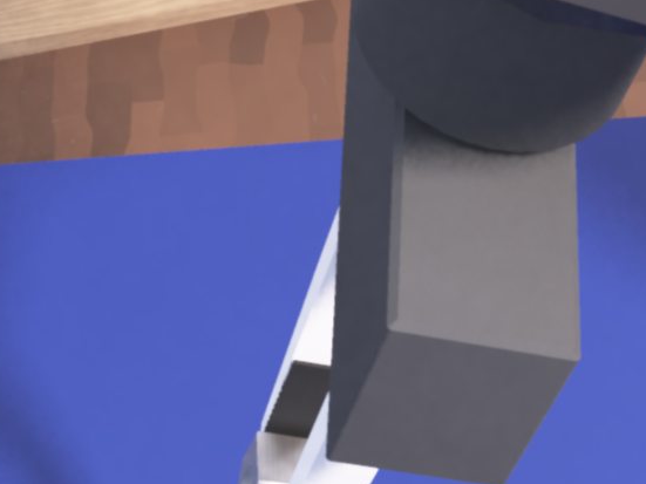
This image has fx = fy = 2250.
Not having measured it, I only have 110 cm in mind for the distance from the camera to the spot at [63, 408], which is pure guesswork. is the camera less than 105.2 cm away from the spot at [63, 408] Yes.
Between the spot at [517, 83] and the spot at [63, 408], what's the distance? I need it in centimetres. About 36.2 cm.
